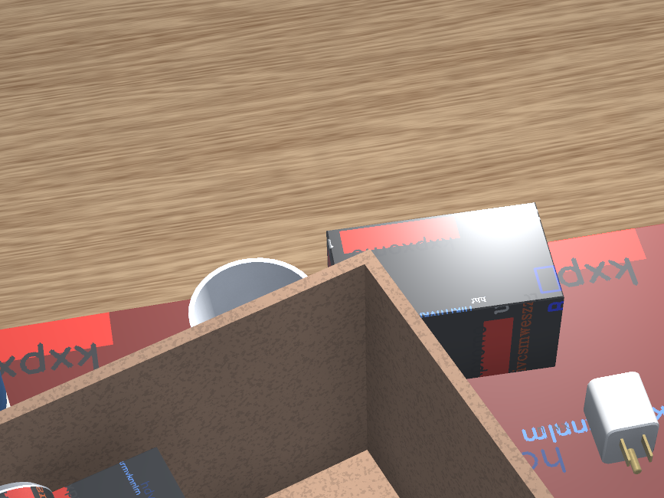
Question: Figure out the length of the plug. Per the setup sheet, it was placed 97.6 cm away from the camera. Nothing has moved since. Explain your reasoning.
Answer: Depth = 97.6 cm (your figure)
Opposite edges: (605, 376), (640, 471)
Size in pixels = √((640 - 605)² + (471 - 376)²) = 101 px
Focal length ≈ 1740 px
Physical size = depth · size in pixels / focal length = 97.6 · 101 / 1740 = 5.7 cm
